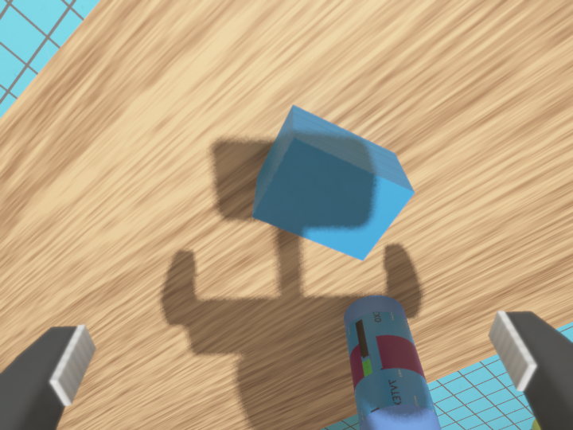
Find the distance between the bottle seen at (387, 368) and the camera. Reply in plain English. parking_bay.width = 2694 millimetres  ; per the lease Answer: The camera sees the bottle seen at (387, 368) at a depth of 230 millimetres.
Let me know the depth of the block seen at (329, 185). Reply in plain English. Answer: The depth of the block seen at (329, 185) is 181 millimetres.
